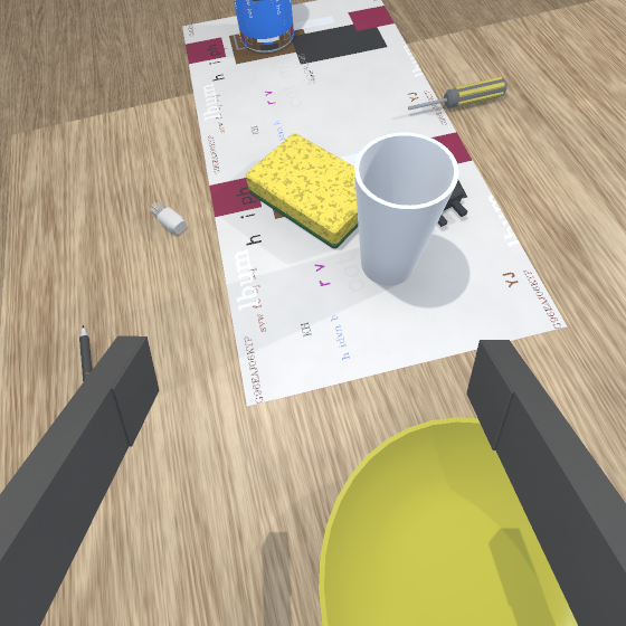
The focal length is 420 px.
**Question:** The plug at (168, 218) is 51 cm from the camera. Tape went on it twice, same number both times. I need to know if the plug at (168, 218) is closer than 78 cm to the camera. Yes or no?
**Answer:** Yes.

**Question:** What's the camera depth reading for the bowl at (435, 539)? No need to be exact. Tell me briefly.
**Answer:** The camera is 36 cm from the bowl at (435, 539).

